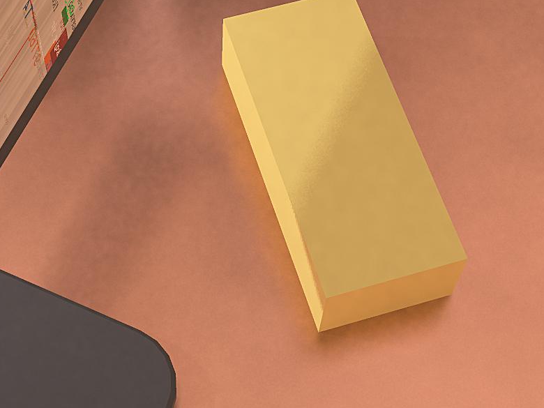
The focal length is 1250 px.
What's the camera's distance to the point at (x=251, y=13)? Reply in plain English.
Close to 546 mm.

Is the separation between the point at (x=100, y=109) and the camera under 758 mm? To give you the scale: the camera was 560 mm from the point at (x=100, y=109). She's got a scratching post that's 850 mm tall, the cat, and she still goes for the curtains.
yes

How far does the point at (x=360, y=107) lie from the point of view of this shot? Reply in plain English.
Depth: 525 mm.

